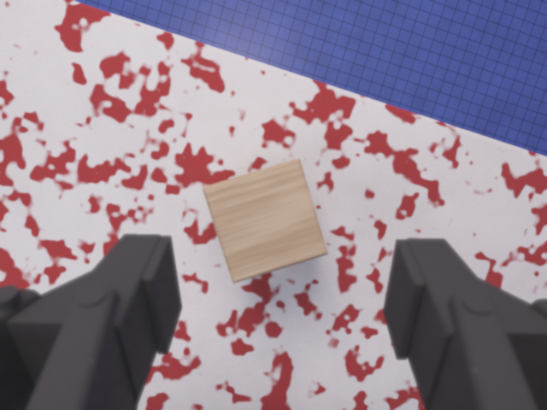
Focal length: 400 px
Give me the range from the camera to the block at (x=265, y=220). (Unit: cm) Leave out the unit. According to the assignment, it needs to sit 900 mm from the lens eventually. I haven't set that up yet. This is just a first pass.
13.5
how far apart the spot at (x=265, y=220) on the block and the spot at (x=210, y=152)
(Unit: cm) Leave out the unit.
4.7
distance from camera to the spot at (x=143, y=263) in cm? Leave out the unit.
8
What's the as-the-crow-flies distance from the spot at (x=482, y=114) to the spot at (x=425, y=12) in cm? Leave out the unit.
22.8
